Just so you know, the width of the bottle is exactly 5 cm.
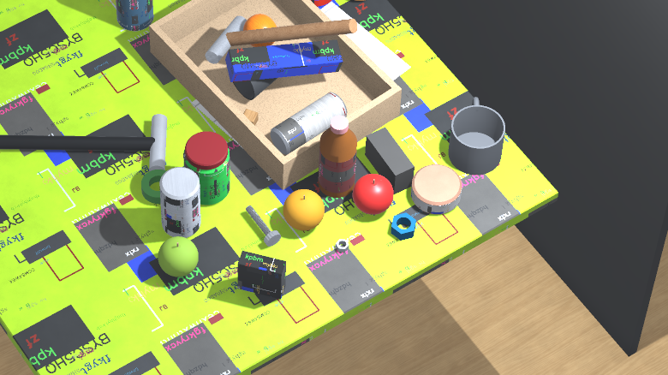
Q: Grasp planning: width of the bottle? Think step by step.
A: True size ~ 5.0 cm (given)
No estimate is needed, so the answer is 5.0 cm.
